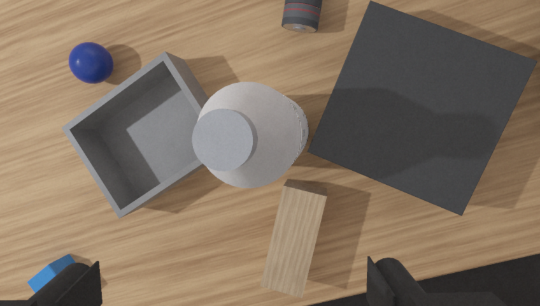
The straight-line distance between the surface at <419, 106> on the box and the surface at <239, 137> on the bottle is 7 inches.
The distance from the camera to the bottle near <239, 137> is 7 inches.
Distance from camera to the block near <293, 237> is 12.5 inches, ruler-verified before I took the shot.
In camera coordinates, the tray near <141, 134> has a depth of 14.5 inches.
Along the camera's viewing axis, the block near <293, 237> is 12.5 inches out.
